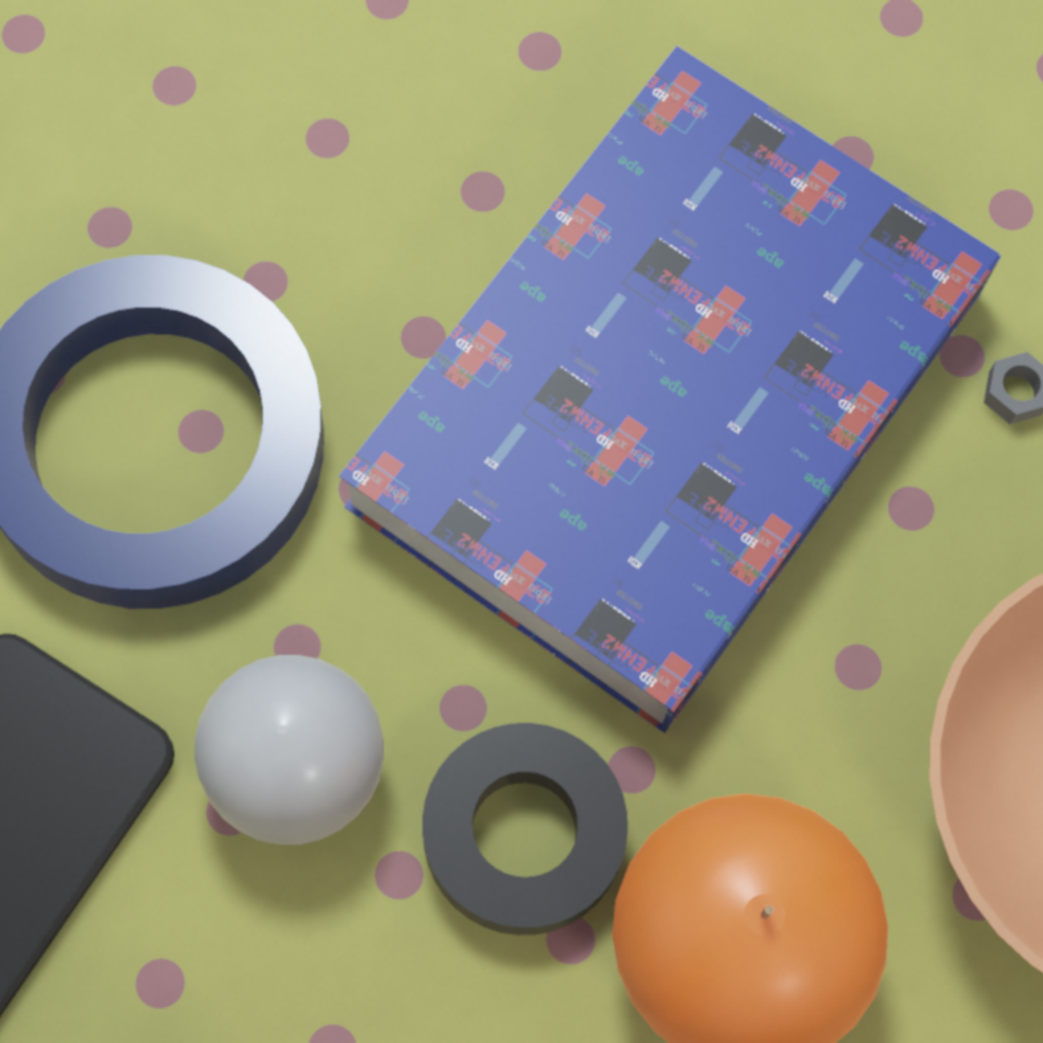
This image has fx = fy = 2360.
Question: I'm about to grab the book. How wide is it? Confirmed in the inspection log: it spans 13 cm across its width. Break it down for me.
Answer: Actual size = 13.0 cm (your figure)
There's nothing to calculate: the width is 13.0 cm.
